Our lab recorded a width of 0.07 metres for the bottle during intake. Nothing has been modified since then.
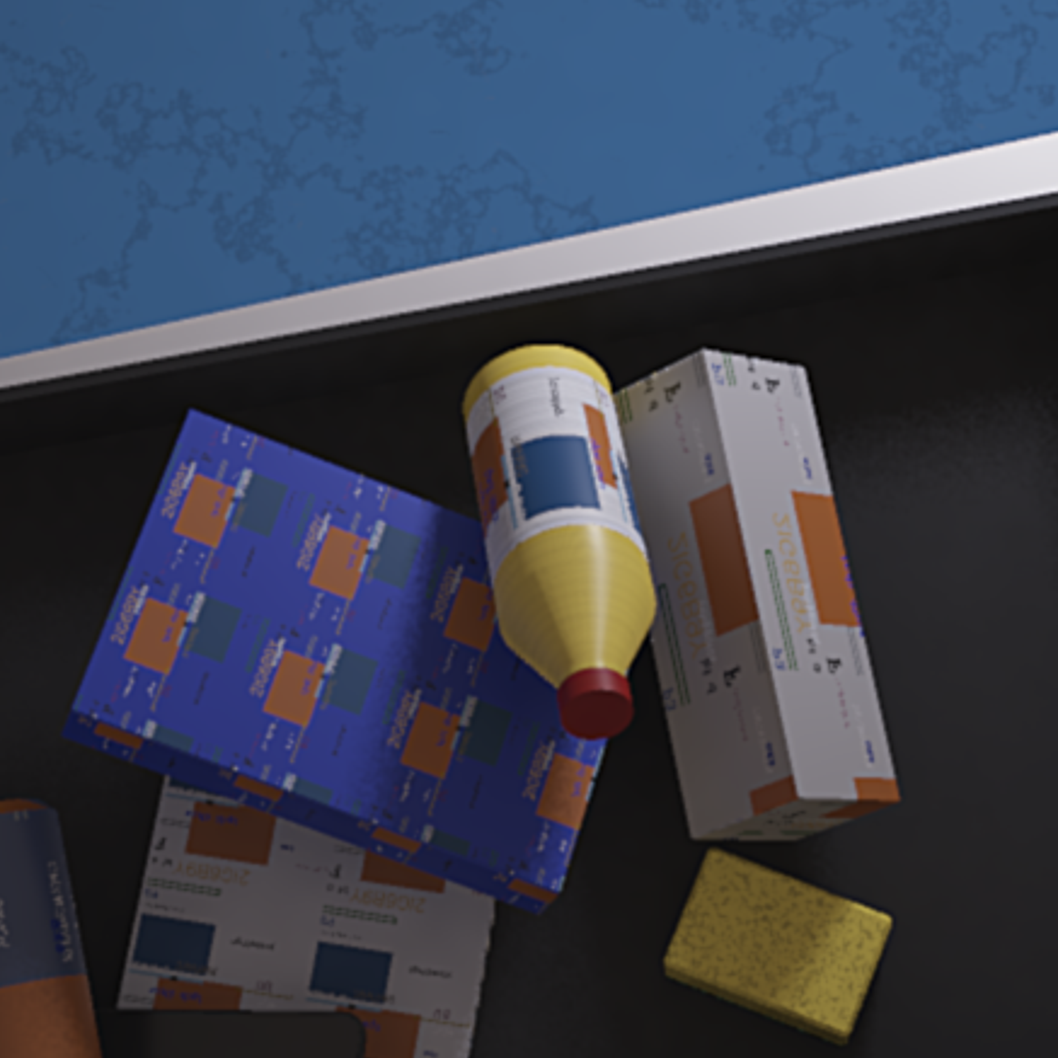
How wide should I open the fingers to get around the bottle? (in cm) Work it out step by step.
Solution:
Actual size ≈ 7.0 cm (as stated)
There's nothing to calculate: the width is 7.0 cm.
